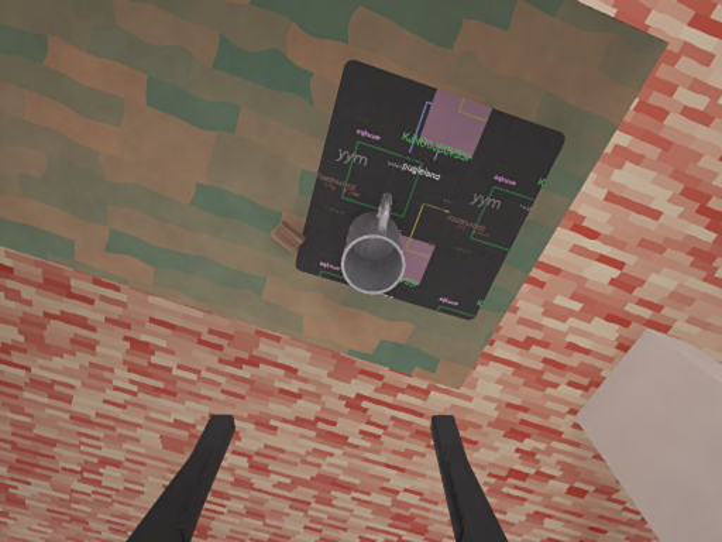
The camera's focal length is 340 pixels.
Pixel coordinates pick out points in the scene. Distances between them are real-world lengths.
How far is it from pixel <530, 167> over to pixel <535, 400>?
about 1325 mm

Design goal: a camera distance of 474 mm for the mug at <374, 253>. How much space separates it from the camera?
about 478 mm

